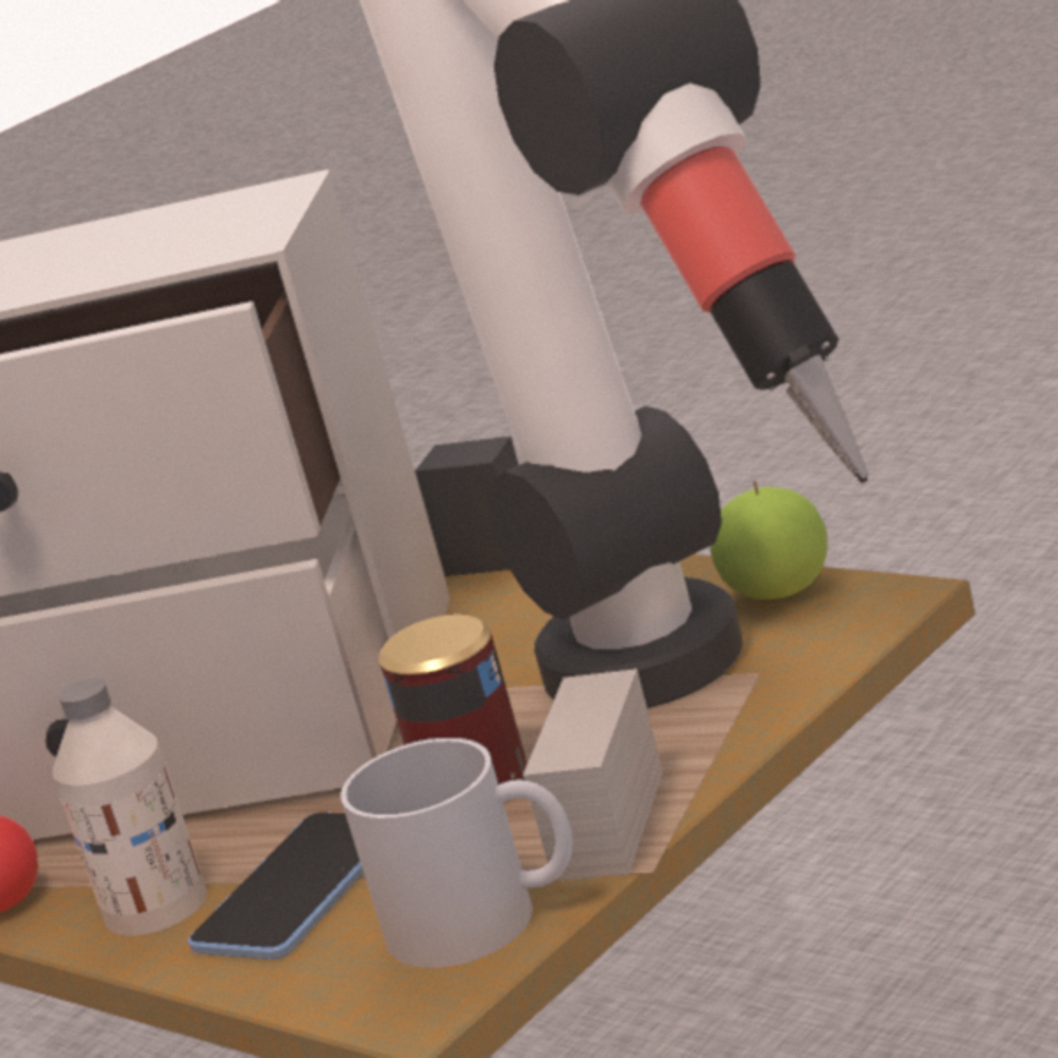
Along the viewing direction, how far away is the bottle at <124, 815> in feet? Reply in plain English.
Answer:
5.5 ft or so.
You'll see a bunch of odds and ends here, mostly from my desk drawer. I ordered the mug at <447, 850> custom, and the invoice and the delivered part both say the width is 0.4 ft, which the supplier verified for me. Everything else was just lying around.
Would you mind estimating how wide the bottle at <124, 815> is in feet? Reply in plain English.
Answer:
0.2 ft
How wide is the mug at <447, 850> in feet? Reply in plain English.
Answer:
0.4 ft
